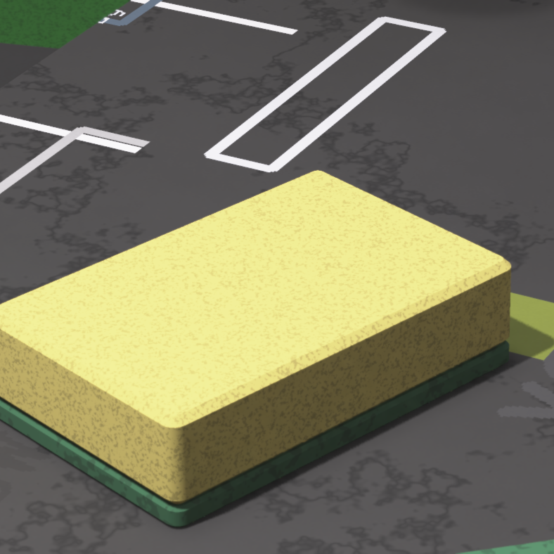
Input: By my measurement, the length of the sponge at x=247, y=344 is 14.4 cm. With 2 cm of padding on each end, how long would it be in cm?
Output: 18.4 cm
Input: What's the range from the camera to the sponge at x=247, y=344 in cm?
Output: 78.2 cm
